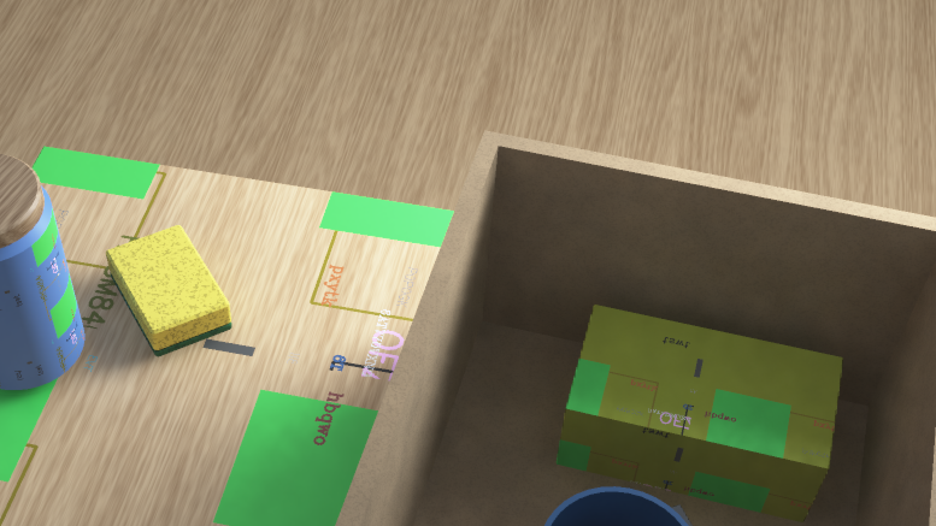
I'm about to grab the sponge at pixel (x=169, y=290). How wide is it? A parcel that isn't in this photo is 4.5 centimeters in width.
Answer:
about 6.5 centimeters
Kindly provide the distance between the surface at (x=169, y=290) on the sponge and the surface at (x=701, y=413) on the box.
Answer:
about 38.6 centimeters
